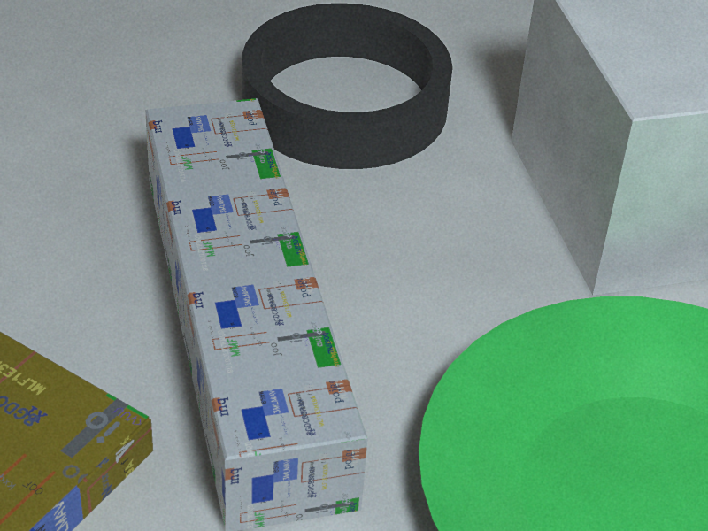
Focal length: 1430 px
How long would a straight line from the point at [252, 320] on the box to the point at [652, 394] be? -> 149 mm
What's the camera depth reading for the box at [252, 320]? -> 491 mm
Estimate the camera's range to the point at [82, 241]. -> 574 mm
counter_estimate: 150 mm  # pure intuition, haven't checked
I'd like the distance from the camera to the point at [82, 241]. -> 574 mm
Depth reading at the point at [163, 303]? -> 550 mm
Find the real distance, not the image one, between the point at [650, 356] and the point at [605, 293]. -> 45 mm
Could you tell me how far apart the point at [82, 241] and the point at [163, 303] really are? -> 49 mm
